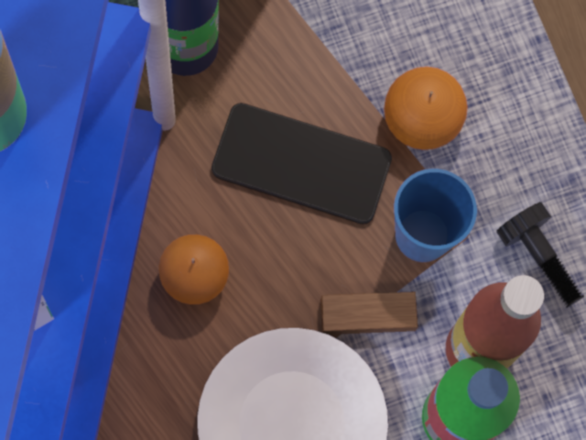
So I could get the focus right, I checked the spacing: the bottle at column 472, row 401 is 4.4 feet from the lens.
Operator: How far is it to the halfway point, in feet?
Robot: 2.2 feet
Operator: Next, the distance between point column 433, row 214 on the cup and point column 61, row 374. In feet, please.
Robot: approximately 1.5 feet
